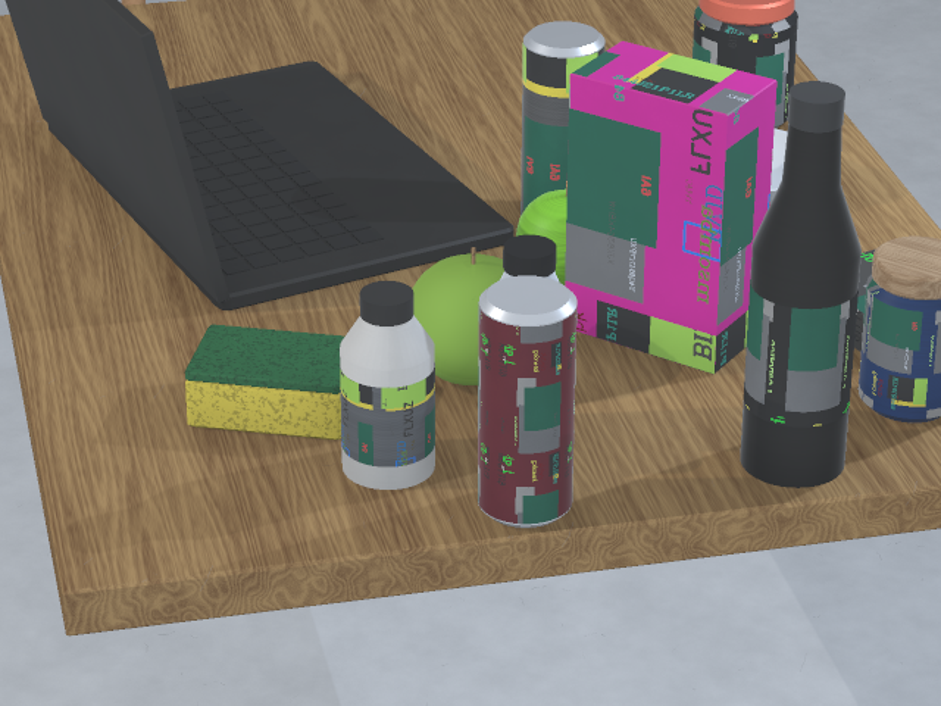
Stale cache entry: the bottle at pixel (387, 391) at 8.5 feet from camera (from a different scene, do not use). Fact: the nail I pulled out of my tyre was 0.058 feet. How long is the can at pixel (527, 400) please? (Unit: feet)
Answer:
0.5 feet
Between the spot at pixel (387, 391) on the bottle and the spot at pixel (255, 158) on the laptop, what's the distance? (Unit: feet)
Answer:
1.4 feet
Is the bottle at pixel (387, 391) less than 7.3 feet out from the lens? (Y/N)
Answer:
Y
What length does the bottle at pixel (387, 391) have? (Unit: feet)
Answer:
0.4 feet
